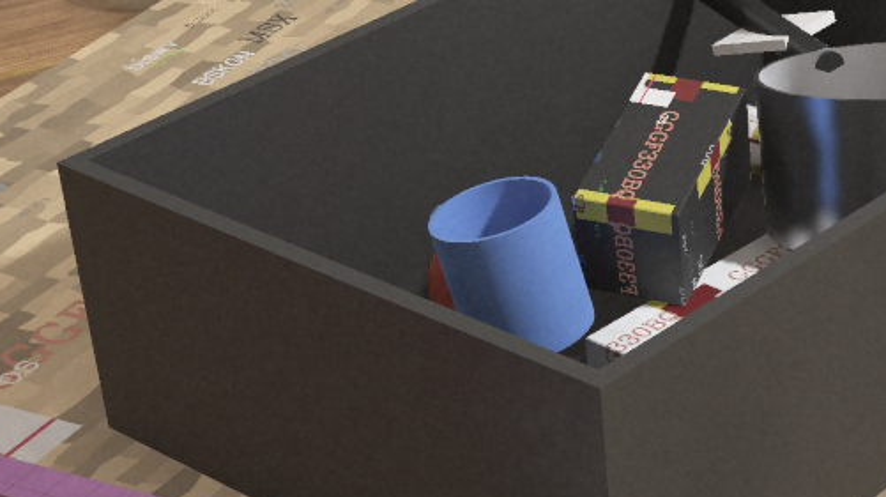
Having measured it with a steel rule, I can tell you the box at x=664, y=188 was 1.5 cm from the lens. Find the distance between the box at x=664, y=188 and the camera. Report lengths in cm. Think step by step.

1.5 cm can't be right, so I'll go by the picture.
True size ≈ 14.2 cm
Edge pixels: (608, 291), (715, 84)
Size in the image = sqrt((715 - 608)^2 + (291 - 84)^2) = 233 px
Focal length ≈ 2550 px
Depth = focal length * true size / size in the image = 2550 * 14.2 / 233 = 155.4 cm
